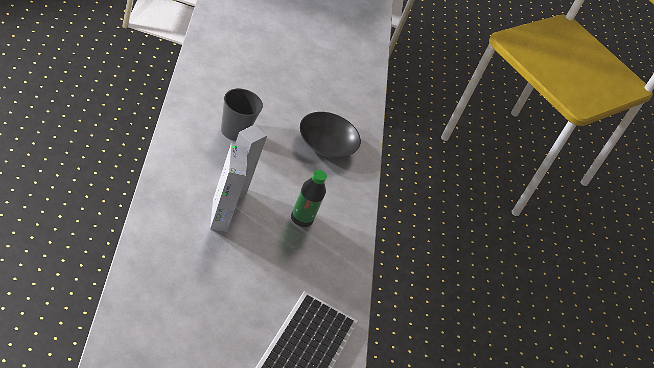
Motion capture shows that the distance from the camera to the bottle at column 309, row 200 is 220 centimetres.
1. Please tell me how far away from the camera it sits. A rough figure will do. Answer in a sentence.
Measured from the camera, the bottle at column 309, row 200 is 220 centimetres away.
